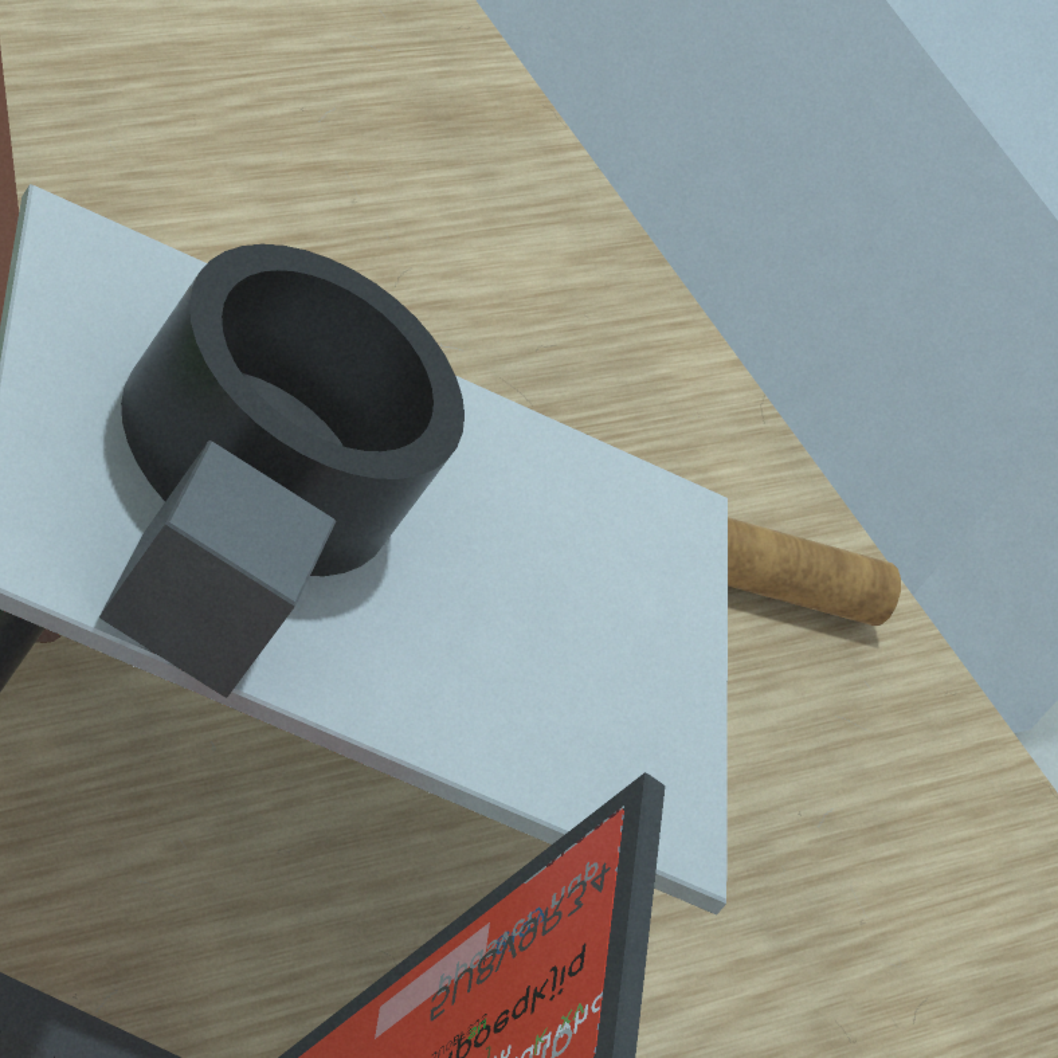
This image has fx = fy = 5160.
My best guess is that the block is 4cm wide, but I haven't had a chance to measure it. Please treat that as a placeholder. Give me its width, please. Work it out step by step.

Depth ≈ 154.8 cm
Edge pixels: (149, 525), (289, 614)
Size in pixels = √((289 - 149)² + (614 - 525)²) = 166 px
Physical size = depth · size in pixels / focal length = 154.8 · 166 / 5160 = 5.0 cm
